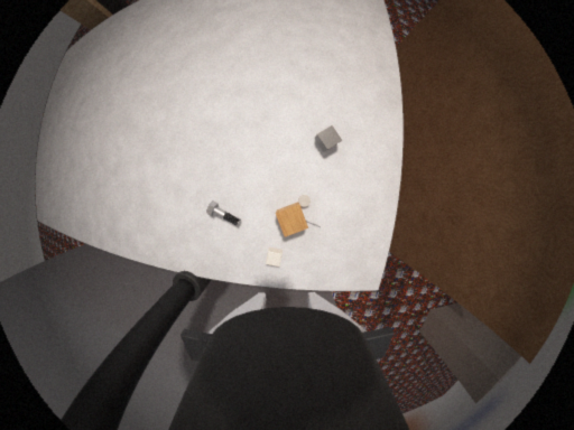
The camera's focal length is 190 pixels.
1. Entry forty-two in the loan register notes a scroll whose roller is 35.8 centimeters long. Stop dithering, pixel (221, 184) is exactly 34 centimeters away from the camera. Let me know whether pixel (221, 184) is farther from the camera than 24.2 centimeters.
yep
